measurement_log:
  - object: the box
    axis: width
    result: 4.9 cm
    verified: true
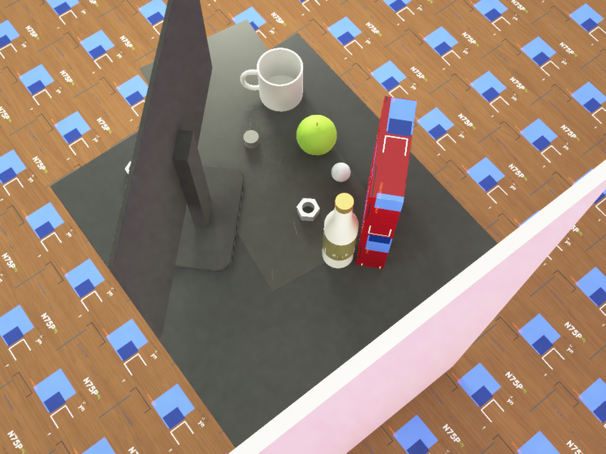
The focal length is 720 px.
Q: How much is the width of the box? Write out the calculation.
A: Actual span ≈ 4.9 cm (given)
No estimate is needed, so the answer is 4.9 cm.
